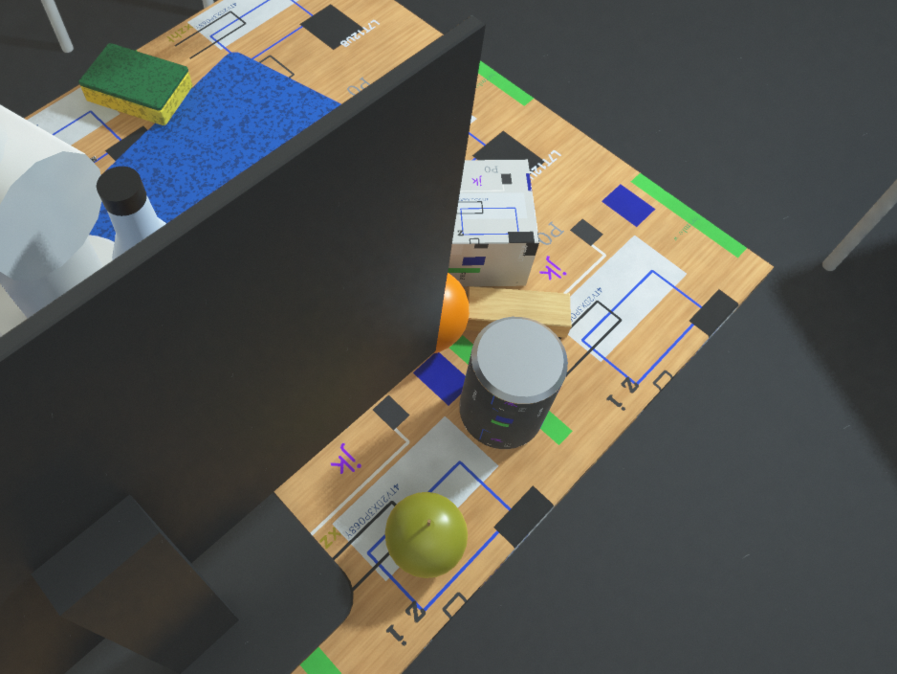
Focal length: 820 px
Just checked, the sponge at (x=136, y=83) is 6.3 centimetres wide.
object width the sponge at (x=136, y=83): 6.3 centimetres.
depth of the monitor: 32.9 centimetres.
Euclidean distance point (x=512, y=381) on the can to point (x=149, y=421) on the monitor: 28.7 centimetres.
